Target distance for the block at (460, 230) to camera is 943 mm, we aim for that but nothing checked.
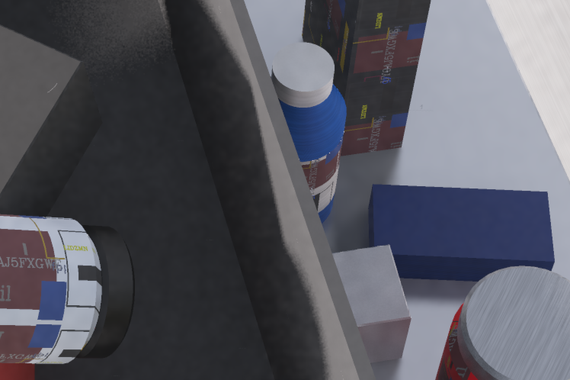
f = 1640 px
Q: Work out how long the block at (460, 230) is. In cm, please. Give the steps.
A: Distance ≈ 84.2 cm
Edges: (368, 230), (552, 238)
Apparent span = √((552 - 368)² + (238 - 230)²) = 184 px
Actual span = distance × apparent span / focal length = 84.2 × 184 / 1640 = 9.4 cm
